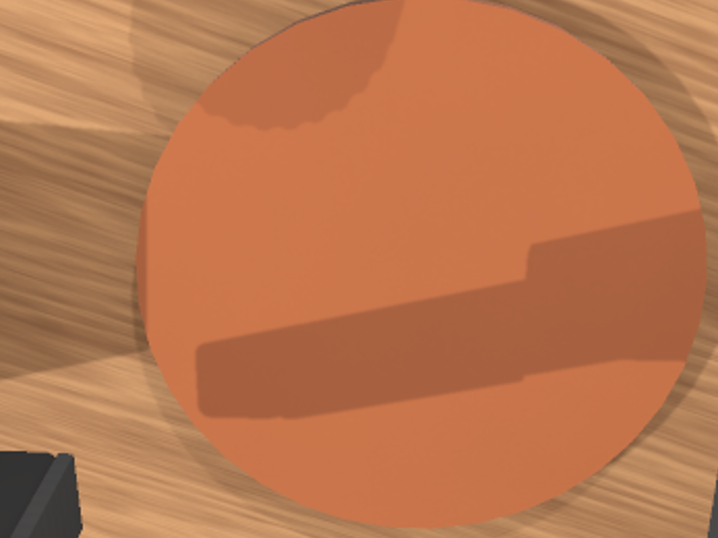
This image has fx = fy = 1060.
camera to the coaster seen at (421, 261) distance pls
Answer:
6.3 inches
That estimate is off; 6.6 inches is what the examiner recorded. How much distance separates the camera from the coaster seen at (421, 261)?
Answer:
6.6 inches
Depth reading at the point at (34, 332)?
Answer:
7.1 inches
